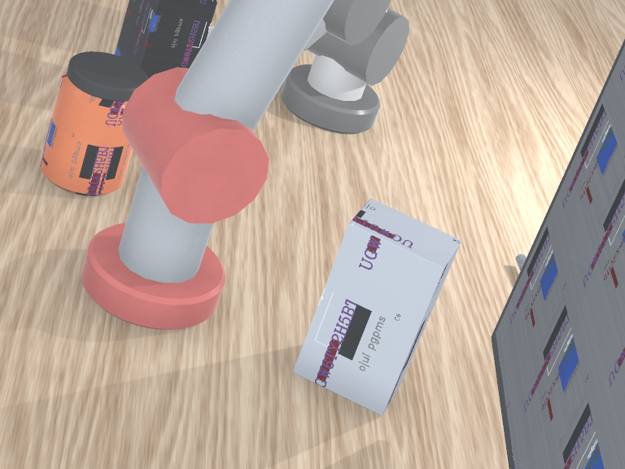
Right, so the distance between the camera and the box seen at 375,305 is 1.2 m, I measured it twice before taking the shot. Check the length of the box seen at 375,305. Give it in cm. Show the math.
Depth = 120.0 cm (from the question)
Endpoints: (337, 394), (411, 217)
Size in the image = sqrt((411 - 337)^2 + (394 - 217)^2) = 192 px
Focal length: about 1310 px
Physical size = depth * size in the image / focal length = 120.0 * 192 / 1310 = 17.6 cm
